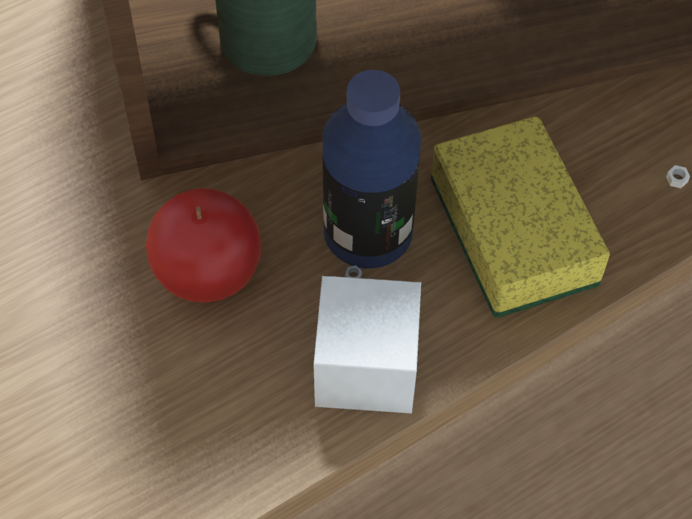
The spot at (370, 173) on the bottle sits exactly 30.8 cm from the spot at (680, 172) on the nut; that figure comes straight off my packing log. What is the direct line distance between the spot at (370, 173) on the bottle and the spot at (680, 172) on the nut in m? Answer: 0.308 meters.
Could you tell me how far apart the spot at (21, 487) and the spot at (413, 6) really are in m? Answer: 0.54 meters.
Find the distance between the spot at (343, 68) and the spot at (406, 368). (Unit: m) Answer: 0.324 meters.
